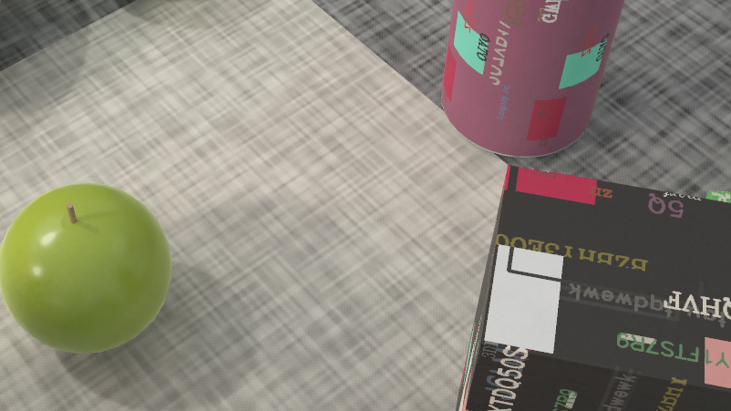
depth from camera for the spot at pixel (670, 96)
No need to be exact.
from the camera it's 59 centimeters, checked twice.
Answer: 59 centimeters
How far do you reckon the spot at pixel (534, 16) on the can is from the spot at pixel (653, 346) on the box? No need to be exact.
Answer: approximately 20 centimeters
